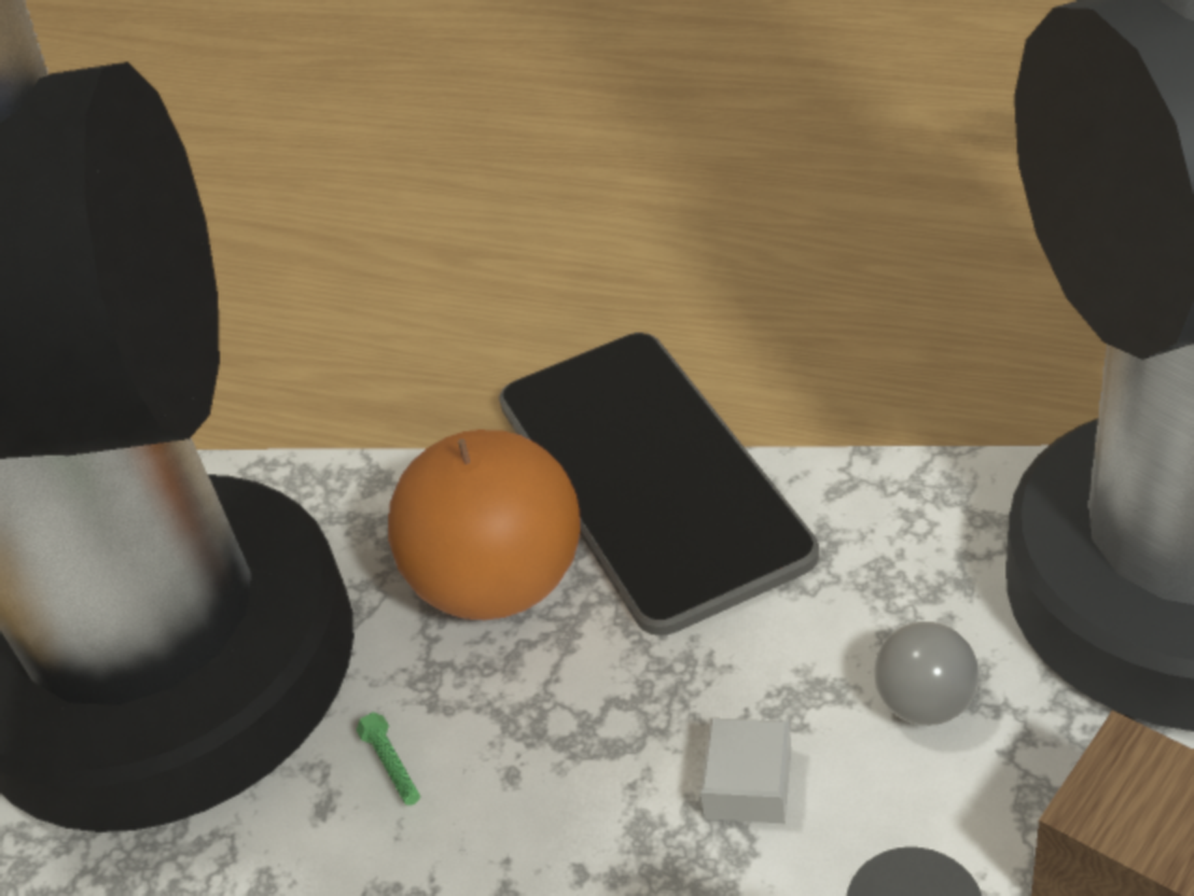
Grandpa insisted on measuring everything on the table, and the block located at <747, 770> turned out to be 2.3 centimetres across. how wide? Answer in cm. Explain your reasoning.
True size: about 2.3 cm (as stated)
No estimate is needed, so the answer is 2.3 cm.
